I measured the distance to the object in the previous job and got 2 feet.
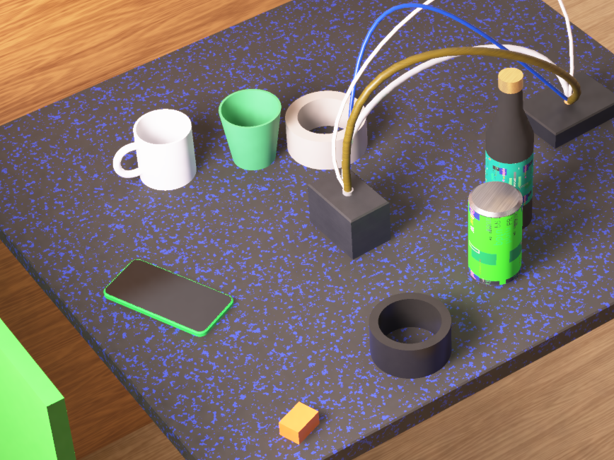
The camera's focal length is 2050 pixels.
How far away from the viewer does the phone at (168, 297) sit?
8.4 feet
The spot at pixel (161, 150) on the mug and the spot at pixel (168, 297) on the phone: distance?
0.7 feet
